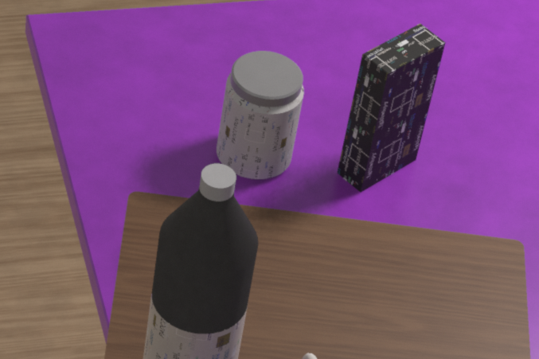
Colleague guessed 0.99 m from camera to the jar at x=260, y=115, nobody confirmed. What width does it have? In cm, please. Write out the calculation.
Depth ≈ 206.7 cm
Endpoints: (223, 108), (298, 122)
Span in the image = √((298 − 223)² + (122 − 108)²) = 76 px
Focal length ≈ 1950 px
Actual span = depth × span in the image ÷ focal length = 206.7 × 76 ÷ 1950 = 8.1 cm
